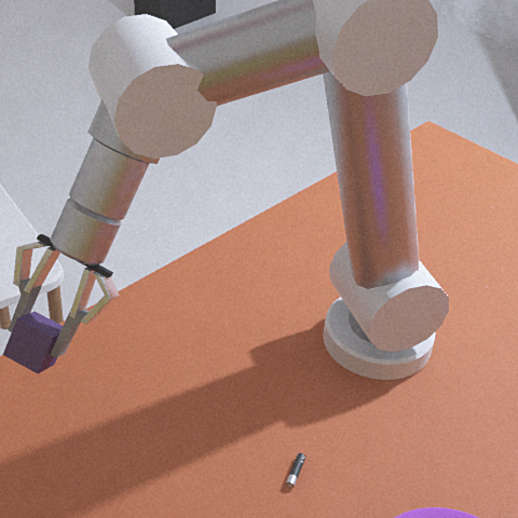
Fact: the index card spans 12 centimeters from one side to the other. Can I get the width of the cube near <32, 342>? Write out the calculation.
Distance from the camera ≈ 98.7 cm
Edge pixels: (12, 330), (51, 349)
Size in the image = √((51 - 12)² + (349 - 330)²) = 43 px
Focal length ≈ 910 px
Physical size = distance from the camera · size in the image / focal length = 98.7 · 43 / 910 = 4.7 cm
